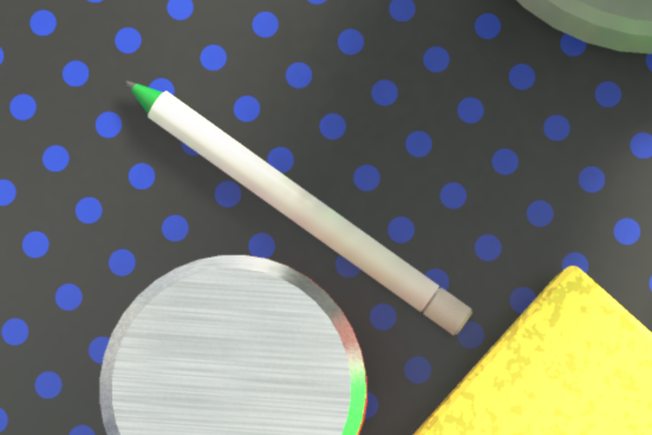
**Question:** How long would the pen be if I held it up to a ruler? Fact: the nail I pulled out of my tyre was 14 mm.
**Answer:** 142 mm

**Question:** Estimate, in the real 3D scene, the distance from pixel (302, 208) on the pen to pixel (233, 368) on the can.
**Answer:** 115 mm

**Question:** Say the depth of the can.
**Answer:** 472 mm

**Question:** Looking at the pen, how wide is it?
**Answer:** 10 mm

